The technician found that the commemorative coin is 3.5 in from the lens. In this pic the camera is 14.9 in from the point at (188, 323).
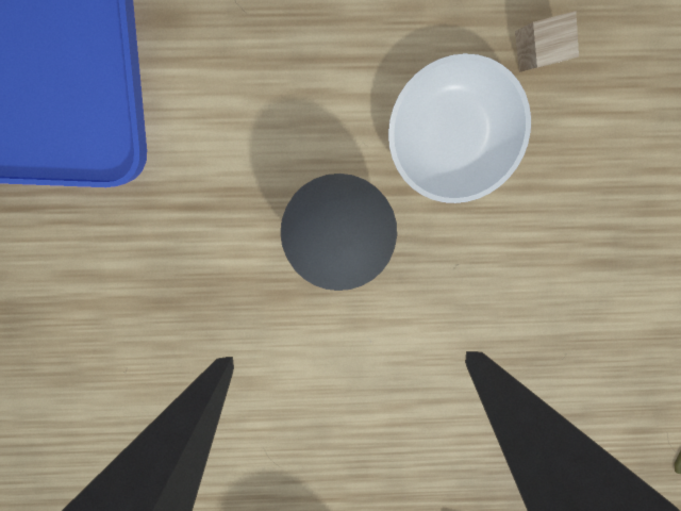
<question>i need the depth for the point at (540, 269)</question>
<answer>14.6 in</answer>
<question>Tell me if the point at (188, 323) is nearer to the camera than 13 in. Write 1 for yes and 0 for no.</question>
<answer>0</answer>
